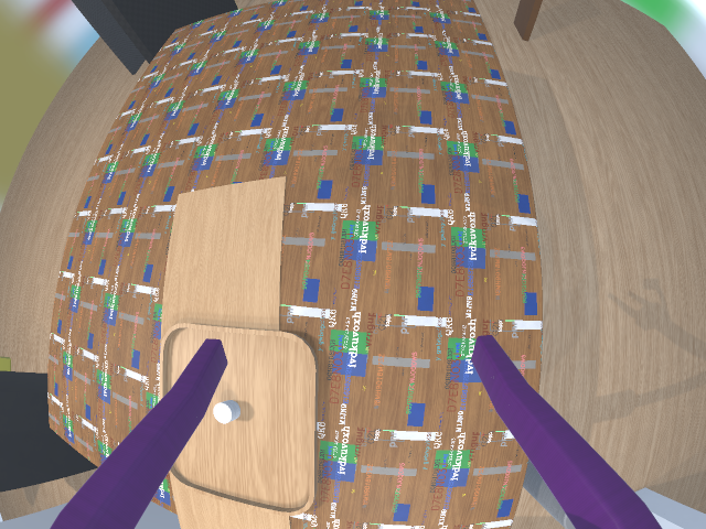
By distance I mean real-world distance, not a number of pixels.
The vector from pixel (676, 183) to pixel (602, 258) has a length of 41.9 in.
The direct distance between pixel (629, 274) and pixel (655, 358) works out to 17.7 in.
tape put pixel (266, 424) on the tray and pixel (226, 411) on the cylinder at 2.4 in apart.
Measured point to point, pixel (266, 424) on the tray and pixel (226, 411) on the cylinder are 2.4 in apart.
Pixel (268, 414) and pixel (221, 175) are 16.6 in apart.
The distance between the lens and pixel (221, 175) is 19.8 in.
